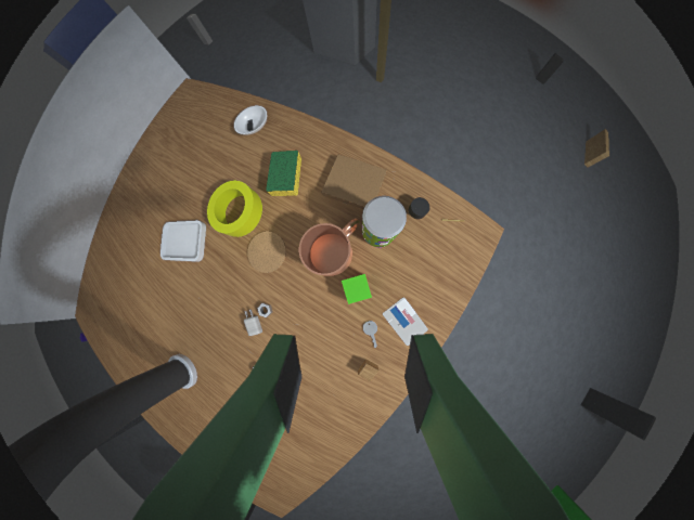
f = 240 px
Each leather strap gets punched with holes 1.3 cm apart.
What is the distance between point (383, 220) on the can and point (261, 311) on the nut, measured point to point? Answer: 30.4 cm
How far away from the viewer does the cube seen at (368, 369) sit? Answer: 42.5 cm
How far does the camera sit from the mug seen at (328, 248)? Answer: 47 cm
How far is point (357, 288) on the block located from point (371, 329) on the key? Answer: 9.6 cm
